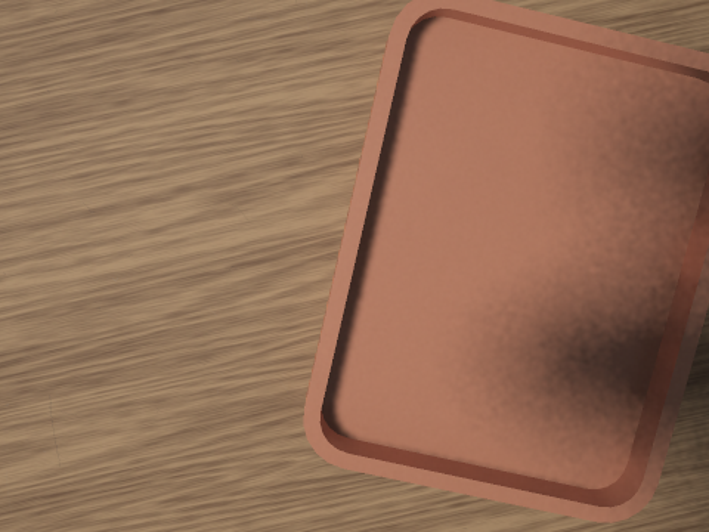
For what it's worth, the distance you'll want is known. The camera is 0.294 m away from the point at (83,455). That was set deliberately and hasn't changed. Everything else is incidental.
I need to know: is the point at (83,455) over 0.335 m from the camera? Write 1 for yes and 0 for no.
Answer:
0
